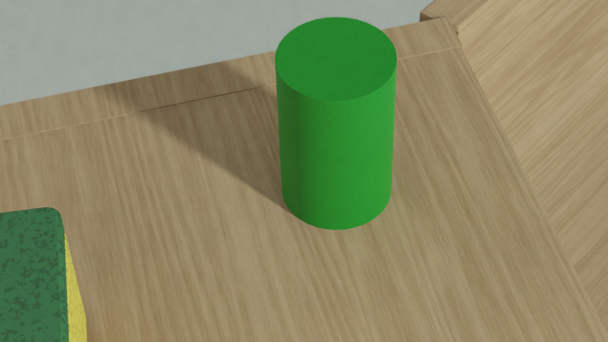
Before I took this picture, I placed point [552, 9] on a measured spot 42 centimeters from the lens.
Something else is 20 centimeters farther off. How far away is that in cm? 62 centimeters
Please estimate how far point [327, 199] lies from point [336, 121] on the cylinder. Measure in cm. 3 centimeters
